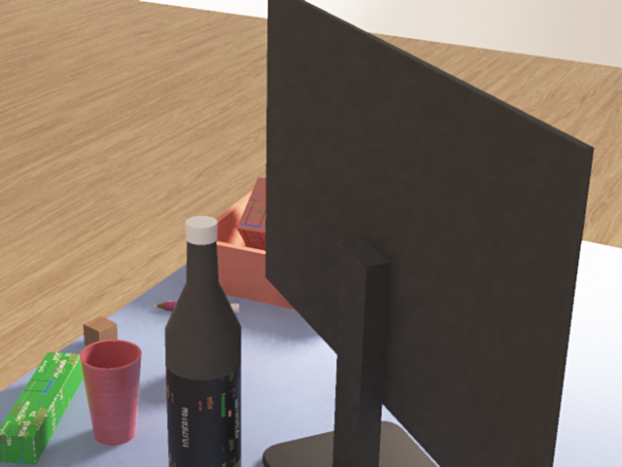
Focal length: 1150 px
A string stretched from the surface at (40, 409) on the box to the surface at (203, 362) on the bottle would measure 26.4cm.
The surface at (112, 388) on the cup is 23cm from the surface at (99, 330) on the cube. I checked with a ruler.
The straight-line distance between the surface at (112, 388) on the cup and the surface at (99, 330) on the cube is 23cm.
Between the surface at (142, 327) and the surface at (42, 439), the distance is 30.4cm.
